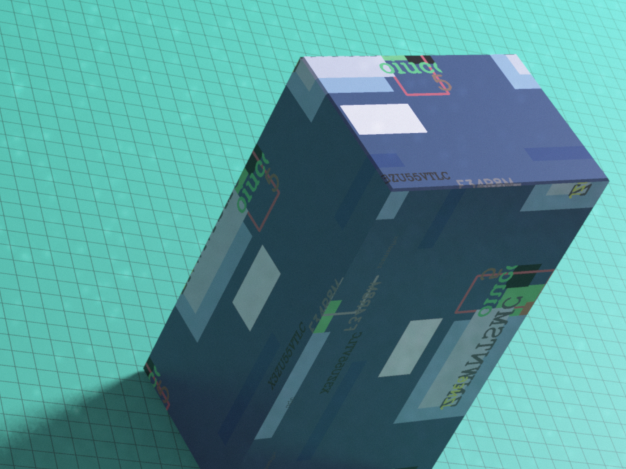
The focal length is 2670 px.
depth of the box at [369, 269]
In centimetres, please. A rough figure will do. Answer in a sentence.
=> The box at [369, 269] is at a depth of 89 cm.
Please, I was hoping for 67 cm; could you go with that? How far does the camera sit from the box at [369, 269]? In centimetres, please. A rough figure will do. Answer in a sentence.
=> The box at [369, 269] is at a depth of 89 cm.
